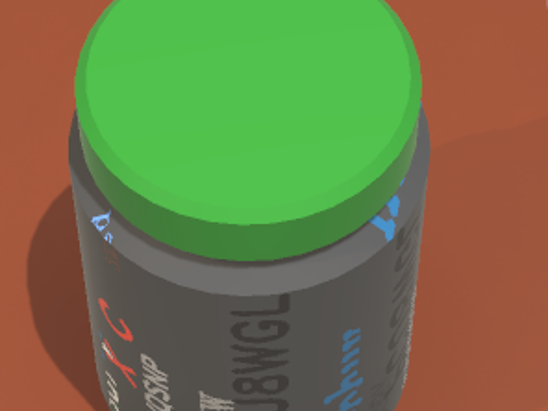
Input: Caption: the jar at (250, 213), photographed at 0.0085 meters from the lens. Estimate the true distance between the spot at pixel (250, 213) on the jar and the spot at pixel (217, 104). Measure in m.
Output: About 0.023 meters.
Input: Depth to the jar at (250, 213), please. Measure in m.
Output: About 0.361 meters, going by the photo. Is 0.0085 meters a typo?
